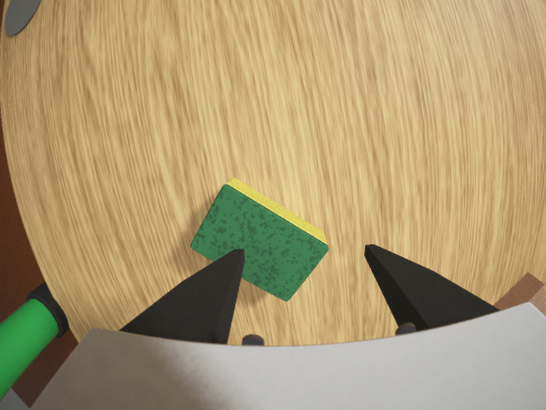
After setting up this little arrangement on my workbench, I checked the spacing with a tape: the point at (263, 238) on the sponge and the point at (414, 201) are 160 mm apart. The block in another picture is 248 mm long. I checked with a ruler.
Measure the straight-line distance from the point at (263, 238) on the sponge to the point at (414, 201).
160 mm.

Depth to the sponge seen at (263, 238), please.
About 227 mm.

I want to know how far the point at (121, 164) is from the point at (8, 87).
About 271 mm.

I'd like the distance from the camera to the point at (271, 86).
About 229 mm.

